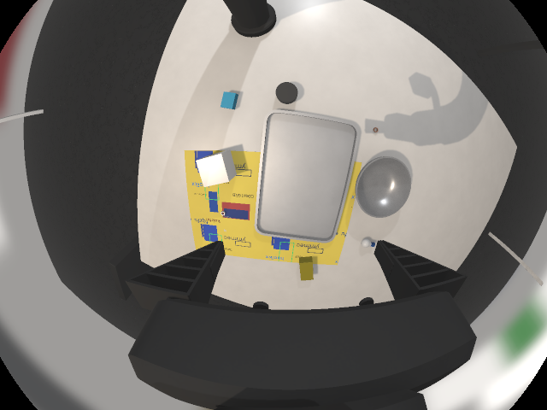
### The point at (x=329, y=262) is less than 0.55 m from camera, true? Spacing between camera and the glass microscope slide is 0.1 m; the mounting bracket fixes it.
Yes.

